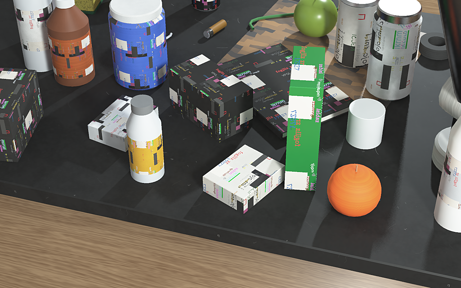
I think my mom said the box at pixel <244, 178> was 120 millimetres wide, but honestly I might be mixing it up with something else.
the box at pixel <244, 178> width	96 millimetres
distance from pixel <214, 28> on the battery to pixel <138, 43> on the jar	226 millimetres
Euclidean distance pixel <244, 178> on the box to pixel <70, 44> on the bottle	378 millimetres
